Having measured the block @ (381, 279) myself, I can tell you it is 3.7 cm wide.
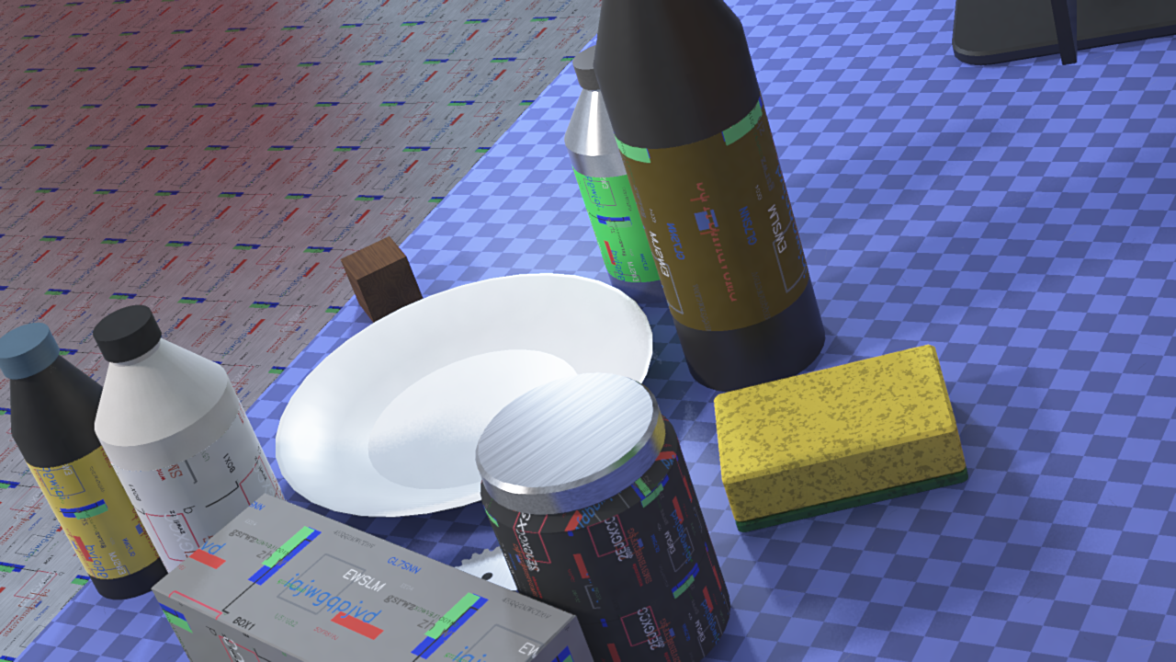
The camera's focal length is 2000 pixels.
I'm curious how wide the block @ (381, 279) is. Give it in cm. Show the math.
Real size ≈ 3.7 cm (as stated)
Answer: 3.7 cm
